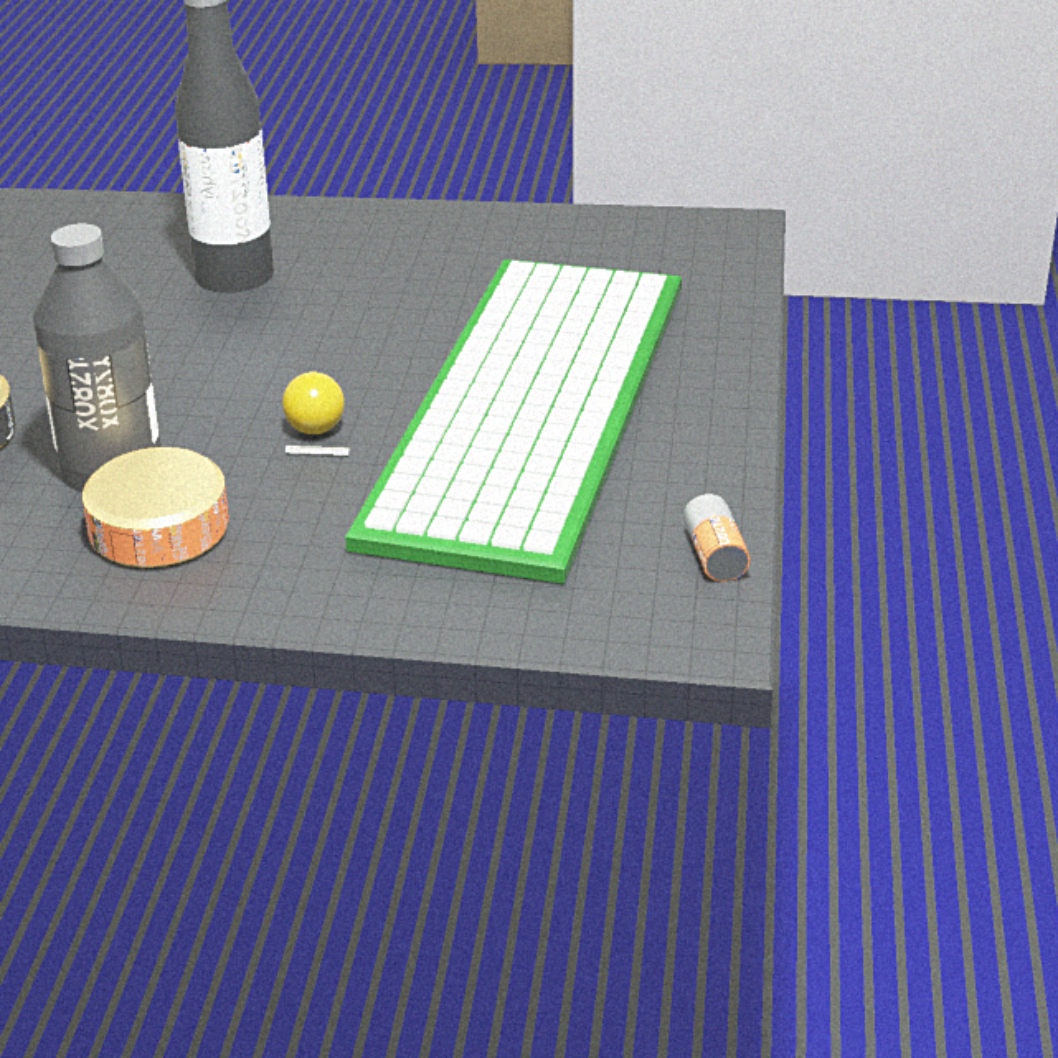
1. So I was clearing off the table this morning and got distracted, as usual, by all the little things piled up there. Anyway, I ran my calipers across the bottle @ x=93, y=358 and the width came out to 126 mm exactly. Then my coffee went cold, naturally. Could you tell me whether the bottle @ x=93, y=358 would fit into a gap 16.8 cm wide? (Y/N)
Y.
